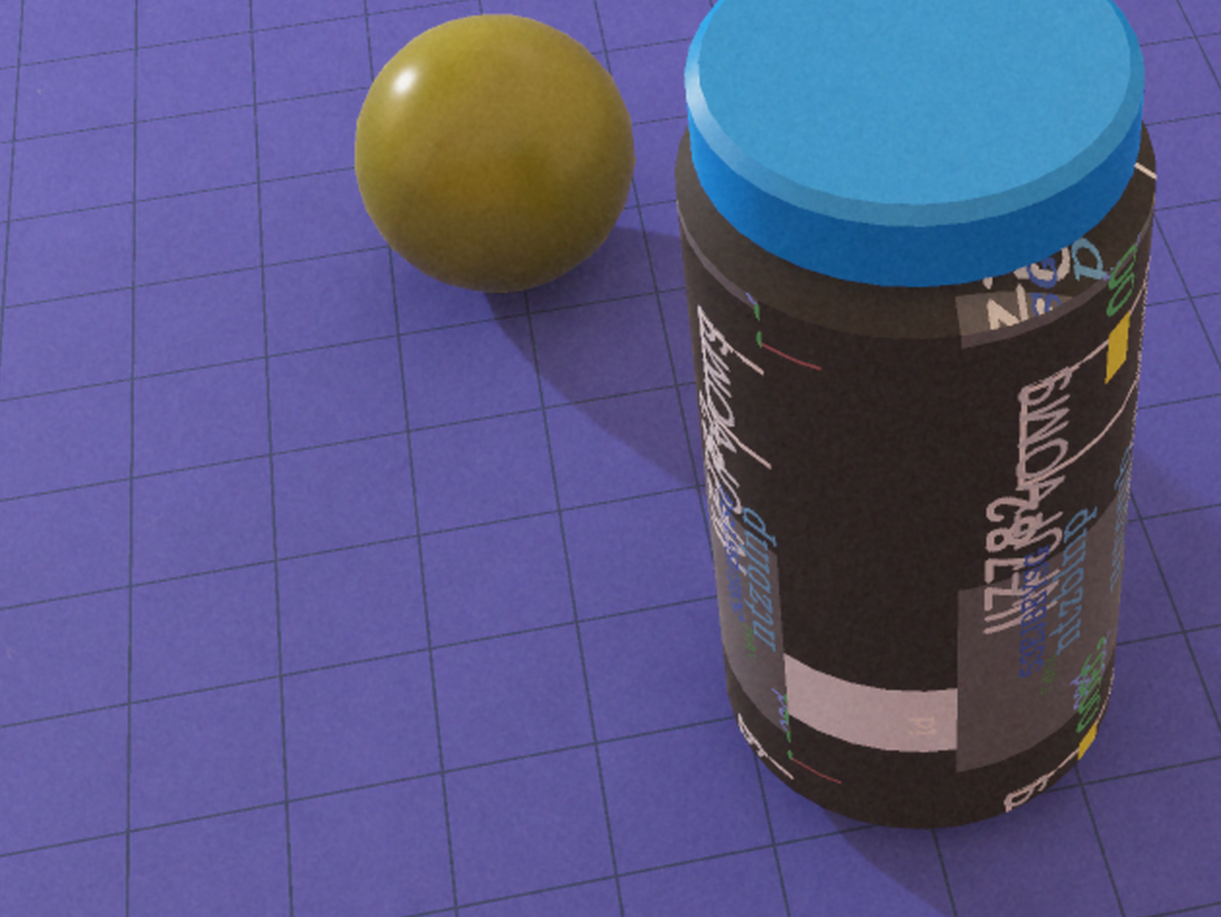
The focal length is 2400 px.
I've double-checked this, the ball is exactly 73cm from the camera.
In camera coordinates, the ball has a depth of 73cm.
